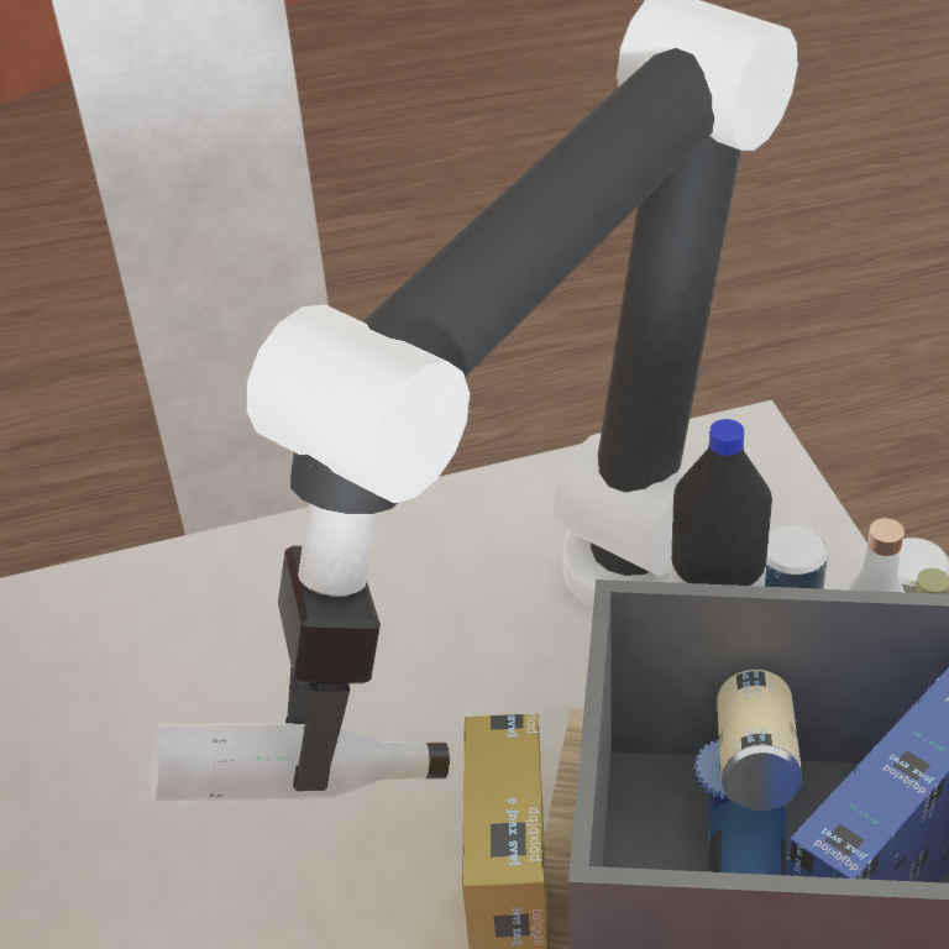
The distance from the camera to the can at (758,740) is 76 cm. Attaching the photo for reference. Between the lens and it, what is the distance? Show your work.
Distance ≈ 76.0 cm, as given
There's nothing to calculate: the depth is 76.0 cm.
